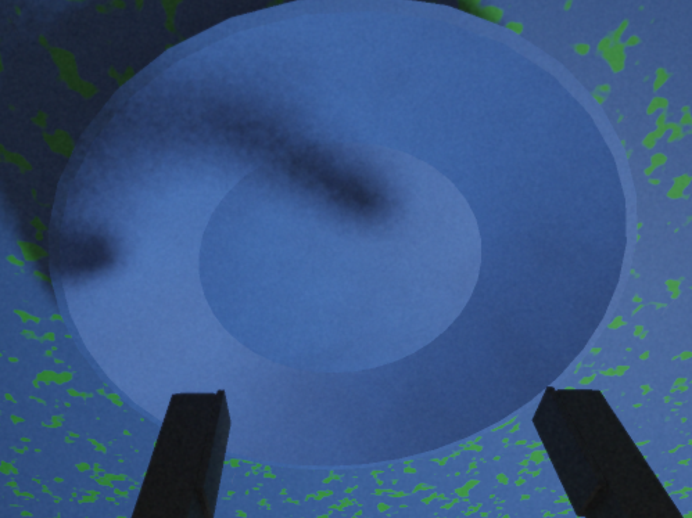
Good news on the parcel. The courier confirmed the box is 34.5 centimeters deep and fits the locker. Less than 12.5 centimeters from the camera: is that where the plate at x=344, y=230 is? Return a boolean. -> False
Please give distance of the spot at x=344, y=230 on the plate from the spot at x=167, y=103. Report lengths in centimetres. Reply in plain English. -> Measured in 3D, the distance from the spot at x=344, y=230 on the plate to the spot at x=167, y=103 is 6.9 centimeters.
